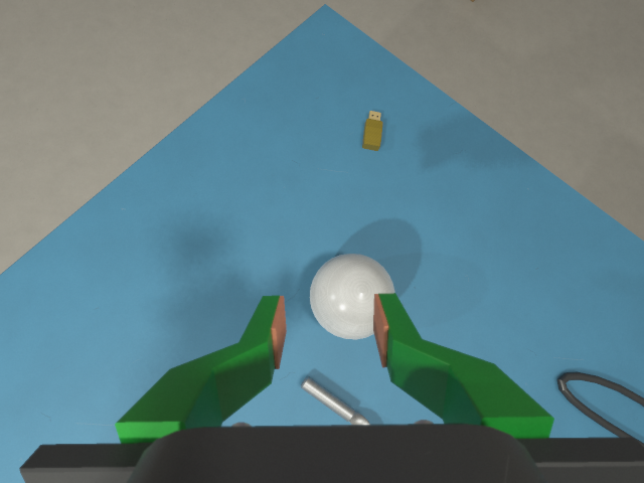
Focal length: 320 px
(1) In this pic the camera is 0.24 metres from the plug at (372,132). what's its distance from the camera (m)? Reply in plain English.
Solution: The camera sees the plug at (372,132) at a depth of 0.24 metres.
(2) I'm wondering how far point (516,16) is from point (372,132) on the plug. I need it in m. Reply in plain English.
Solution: The Euclidean distance from point (372,132) on the plug to point (516,16) measures 1.413 metres.
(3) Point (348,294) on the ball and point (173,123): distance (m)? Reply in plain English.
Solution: Measured point to point, point (348,294) on the ball and point (173,123) are 0.941 metres apart.
